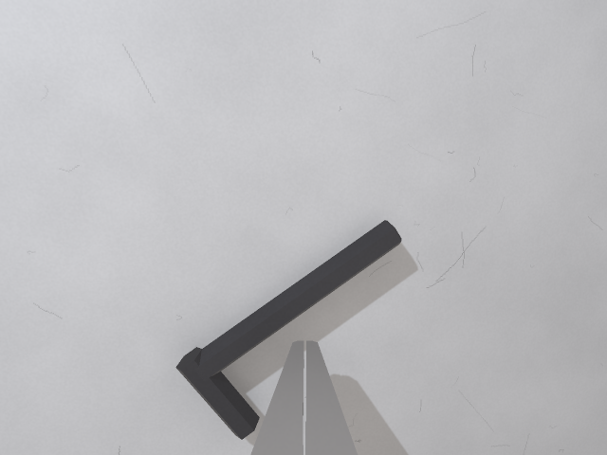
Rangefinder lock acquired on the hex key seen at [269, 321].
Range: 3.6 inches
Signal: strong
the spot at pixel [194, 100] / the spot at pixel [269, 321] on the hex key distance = 2.1 inches.
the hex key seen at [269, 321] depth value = 3.6 inches.
